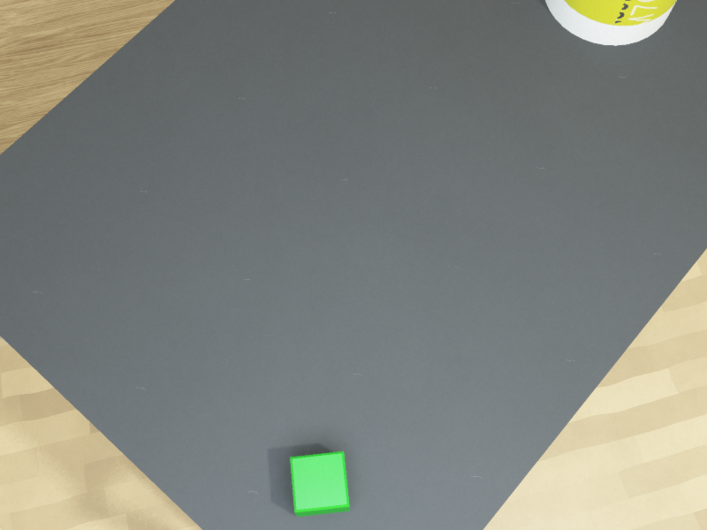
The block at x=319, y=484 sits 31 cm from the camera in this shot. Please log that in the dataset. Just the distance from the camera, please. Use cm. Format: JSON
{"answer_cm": 31}
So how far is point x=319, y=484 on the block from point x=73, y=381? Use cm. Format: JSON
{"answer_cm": 10.4}
